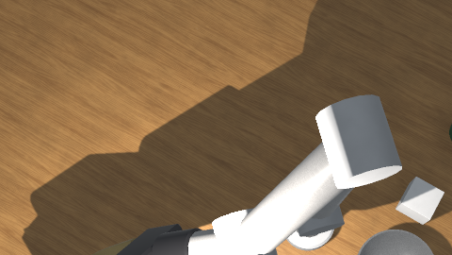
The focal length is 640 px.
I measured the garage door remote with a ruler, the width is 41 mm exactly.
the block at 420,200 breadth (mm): 58
